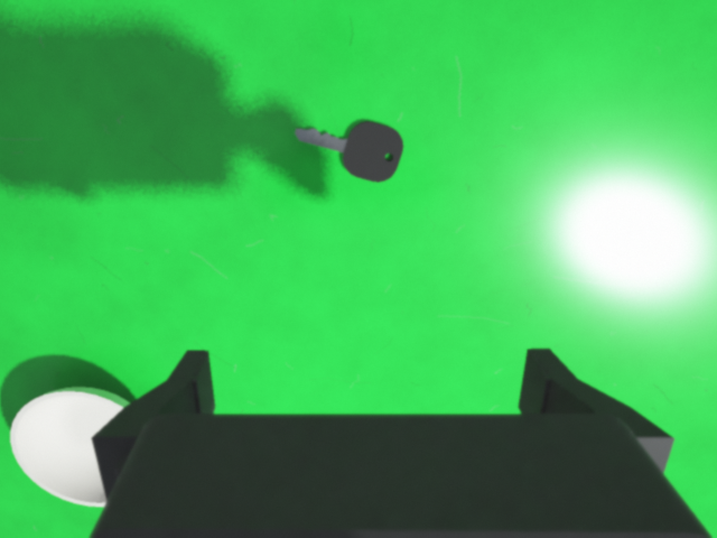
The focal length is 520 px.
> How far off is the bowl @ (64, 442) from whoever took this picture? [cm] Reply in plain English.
About 31.9 cm.
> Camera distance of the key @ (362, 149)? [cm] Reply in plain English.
It's 25.4 cm away.
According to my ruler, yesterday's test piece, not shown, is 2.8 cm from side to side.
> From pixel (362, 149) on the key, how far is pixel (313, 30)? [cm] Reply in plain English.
roughly 5.8 cm
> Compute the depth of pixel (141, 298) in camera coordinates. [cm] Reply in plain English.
28.6 cm or so.
